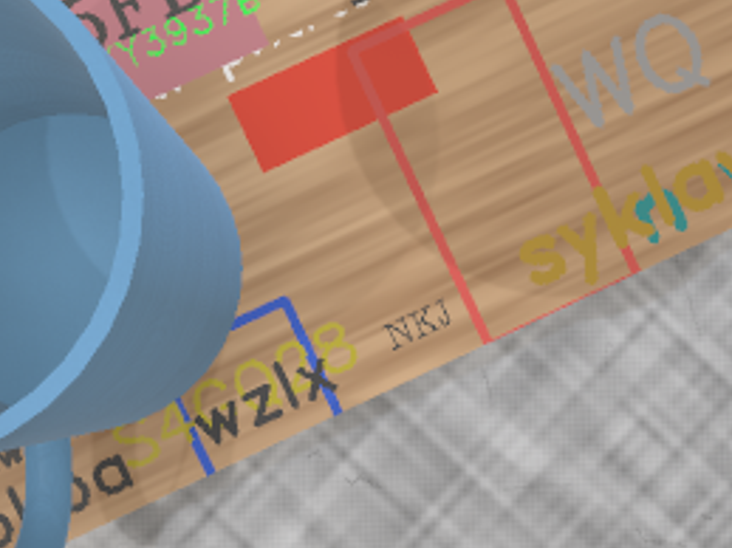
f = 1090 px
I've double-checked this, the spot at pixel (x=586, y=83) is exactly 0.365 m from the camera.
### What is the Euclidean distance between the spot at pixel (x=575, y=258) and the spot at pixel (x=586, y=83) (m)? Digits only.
0.058

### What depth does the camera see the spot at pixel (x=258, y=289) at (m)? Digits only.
0.36

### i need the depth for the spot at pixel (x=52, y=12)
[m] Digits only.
0.217

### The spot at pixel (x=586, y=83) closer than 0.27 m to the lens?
No.

